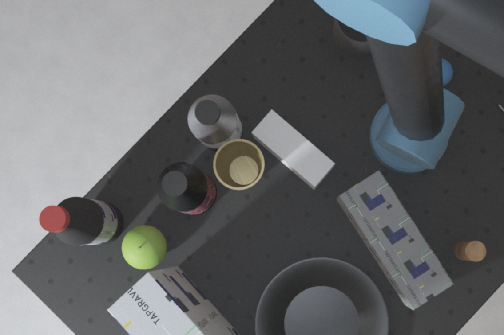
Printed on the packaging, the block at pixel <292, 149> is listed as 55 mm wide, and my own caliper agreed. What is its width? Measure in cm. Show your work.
True size = 5.5 cm (your figure)
So the width is 5.5 cm.
